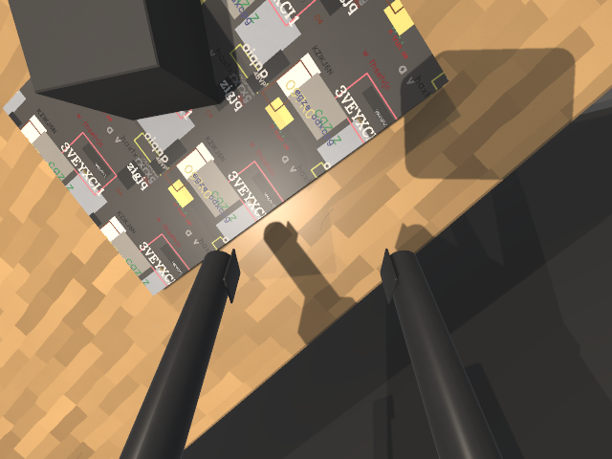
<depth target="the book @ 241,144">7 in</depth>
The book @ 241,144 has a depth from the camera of 7 in.
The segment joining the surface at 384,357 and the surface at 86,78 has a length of 13 in.
